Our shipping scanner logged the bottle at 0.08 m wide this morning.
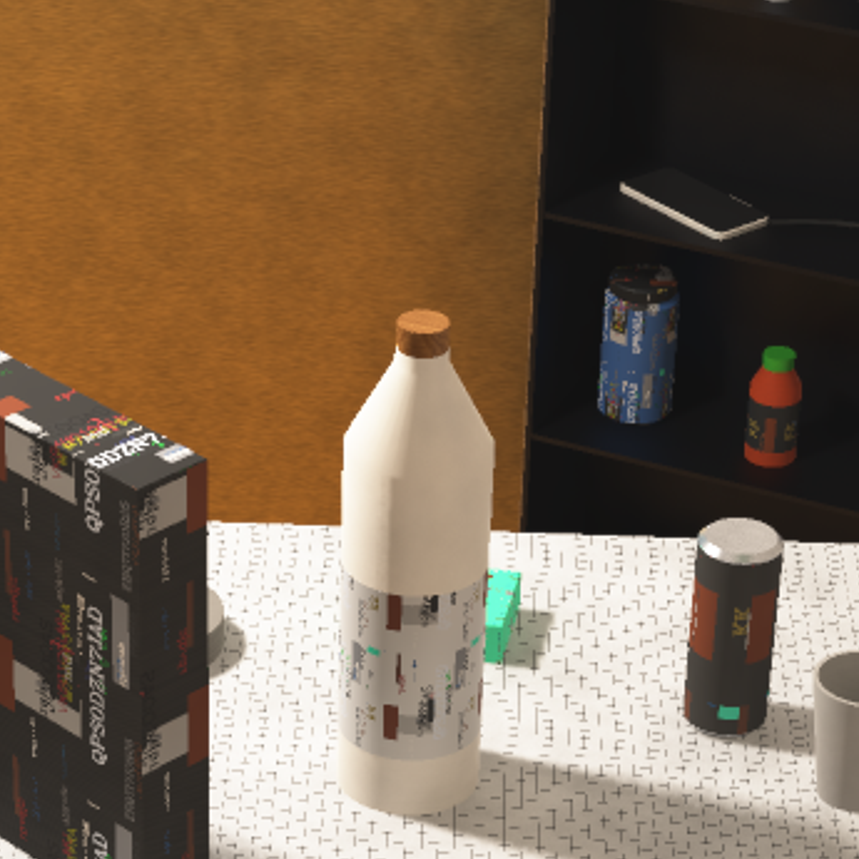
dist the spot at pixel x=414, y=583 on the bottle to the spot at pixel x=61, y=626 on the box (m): 0.2
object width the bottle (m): 0.08
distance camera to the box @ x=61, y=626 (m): 1.9
